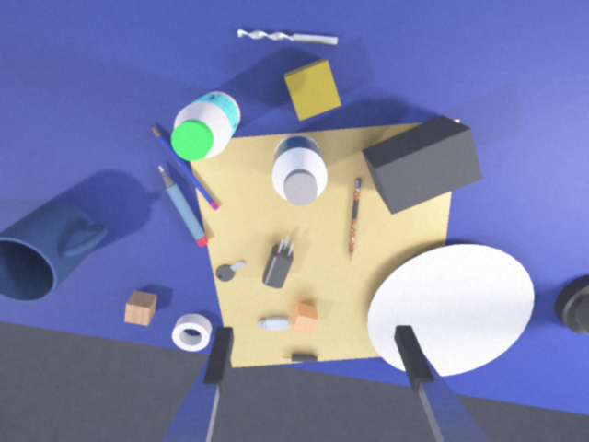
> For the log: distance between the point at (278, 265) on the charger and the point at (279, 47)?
~23.9 centimetres
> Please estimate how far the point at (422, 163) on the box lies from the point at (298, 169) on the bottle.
~12.2 centimetres
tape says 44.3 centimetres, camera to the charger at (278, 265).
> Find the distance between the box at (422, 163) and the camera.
That's 35.1 centimetres.
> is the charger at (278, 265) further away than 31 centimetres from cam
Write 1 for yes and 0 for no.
1
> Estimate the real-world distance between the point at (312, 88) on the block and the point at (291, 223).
It comes to 16.7 centimetres.
